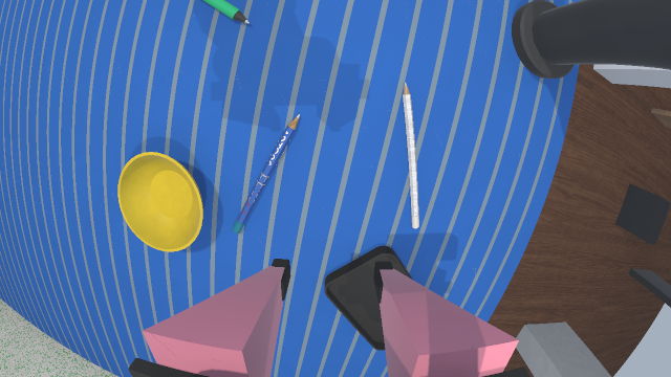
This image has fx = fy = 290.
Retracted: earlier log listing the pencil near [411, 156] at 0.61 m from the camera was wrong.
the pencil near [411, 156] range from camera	0.275 m.
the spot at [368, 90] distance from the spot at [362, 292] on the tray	0.223 m.
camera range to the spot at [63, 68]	0.239 m.
